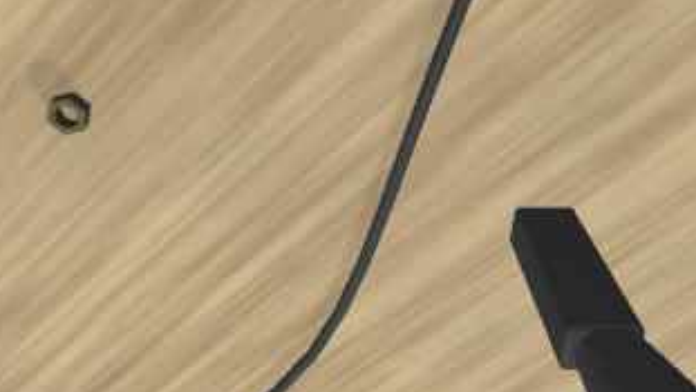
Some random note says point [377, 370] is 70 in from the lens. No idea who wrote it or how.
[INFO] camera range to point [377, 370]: 9 in
